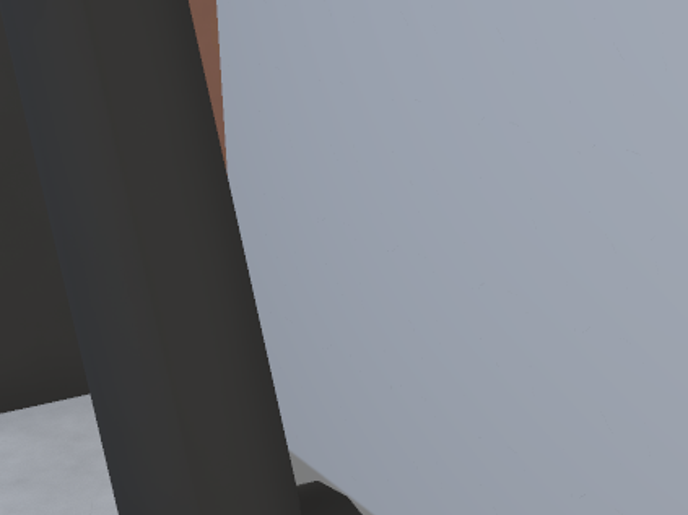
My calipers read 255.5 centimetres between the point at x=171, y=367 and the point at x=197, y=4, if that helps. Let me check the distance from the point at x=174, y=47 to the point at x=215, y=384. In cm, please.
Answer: About 8.5 cm.
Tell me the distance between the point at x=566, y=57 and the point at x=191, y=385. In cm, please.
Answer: About 25.9 cm.
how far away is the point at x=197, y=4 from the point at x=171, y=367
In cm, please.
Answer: 255.5 cm.
